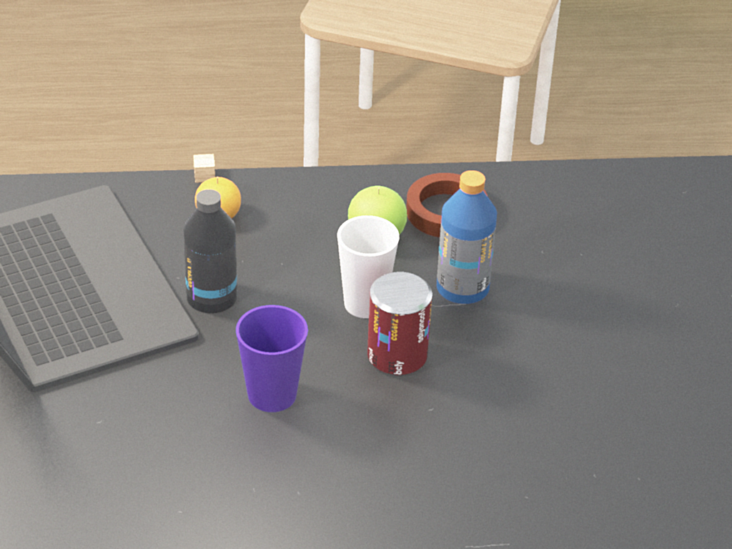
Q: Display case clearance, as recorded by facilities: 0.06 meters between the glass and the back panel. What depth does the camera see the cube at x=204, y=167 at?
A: I'd say 2.47 meters.
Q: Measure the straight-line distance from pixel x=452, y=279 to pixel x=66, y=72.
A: Around 1.91 meters, point to point.
